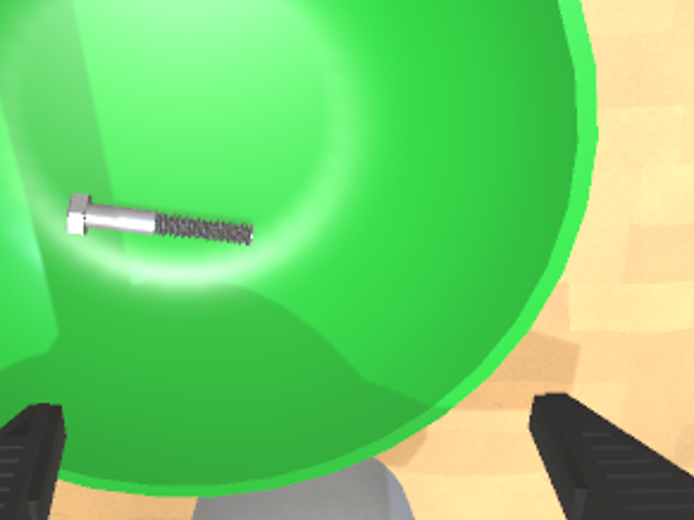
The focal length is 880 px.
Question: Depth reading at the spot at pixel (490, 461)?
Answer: 8.6 in

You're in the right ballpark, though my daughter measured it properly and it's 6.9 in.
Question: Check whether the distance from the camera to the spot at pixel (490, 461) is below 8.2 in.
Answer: yep

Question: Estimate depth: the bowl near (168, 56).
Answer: 4.9 in

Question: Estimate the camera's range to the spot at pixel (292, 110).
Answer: 5.2 in

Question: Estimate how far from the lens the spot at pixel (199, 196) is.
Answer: 5.4 in

